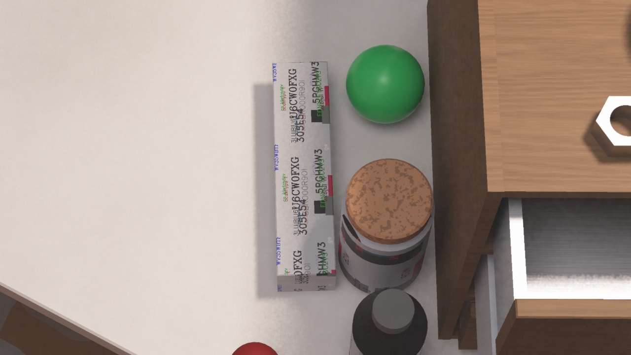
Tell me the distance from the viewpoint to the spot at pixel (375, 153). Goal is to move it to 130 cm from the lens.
around 113.4 cm
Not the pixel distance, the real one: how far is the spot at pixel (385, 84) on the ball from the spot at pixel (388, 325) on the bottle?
around 23.3 cm
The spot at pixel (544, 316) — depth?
around 76.7 cm
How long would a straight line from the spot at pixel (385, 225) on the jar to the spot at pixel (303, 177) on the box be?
around 13.1 cm
